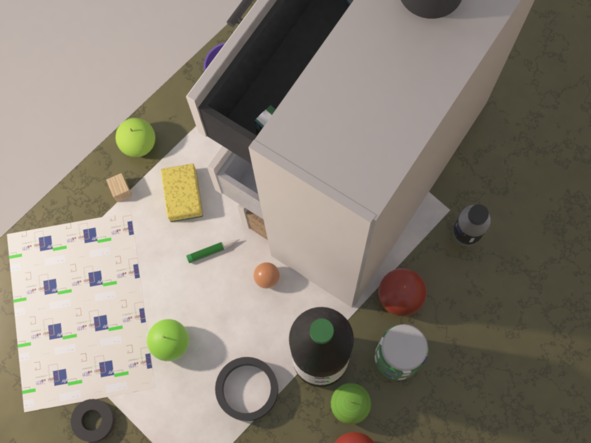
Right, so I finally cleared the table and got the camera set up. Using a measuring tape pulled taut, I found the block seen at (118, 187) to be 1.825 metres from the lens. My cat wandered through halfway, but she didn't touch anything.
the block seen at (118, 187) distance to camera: 1.825 metres.
